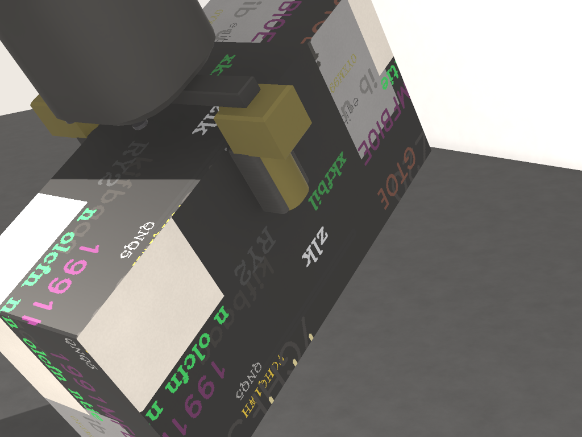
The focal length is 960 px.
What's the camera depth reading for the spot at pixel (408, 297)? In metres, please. 2.377
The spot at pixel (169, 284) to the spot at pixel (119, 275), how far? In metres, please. 0.019
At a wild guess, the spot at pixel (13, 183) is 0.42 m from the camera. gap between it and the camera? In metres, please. 3.845
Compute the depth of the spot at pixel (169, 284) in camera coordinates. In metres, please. 0.296
